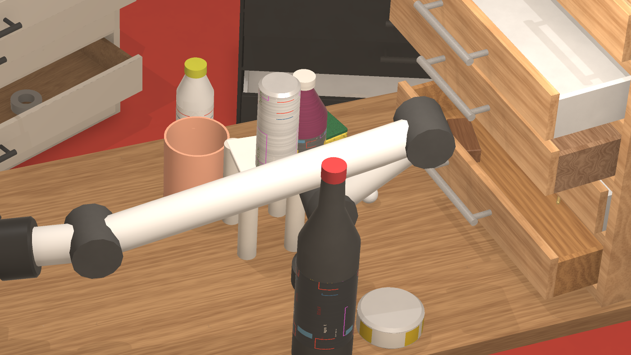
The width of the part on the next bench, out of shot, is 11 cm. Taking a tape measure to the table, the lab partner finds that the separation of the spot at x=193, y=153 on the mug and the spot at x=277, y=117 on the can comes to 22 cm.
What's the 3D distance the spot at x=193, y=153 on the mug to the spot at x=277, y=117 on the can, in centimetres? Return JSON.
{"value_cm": 22}

